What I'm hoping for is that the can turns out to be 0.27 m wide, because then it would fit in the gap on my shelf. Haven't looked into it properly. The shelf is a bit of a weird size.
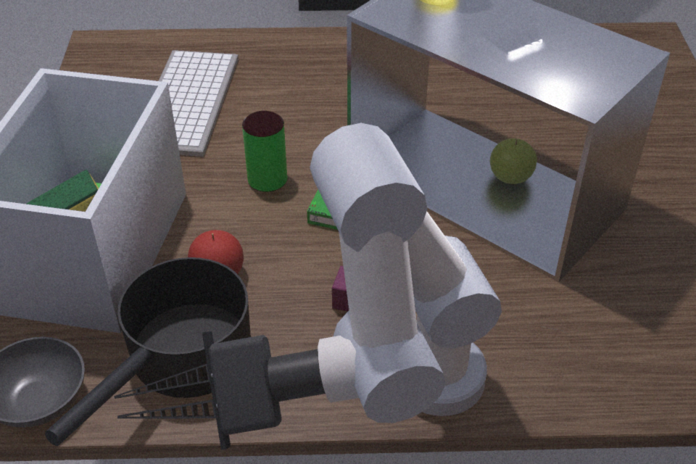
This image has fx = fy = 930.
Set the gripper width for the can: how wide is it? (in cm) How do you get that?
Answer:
Depth ≈ 147.2 cm
Edge pixels: (245, 153), (285, 149)
Apparent size = √((285 - 245)² + (153 - 149)²) = 40 px
True size = depth · apparent size / focal length = 147.2 · 40 / 930 = 6.3 cm
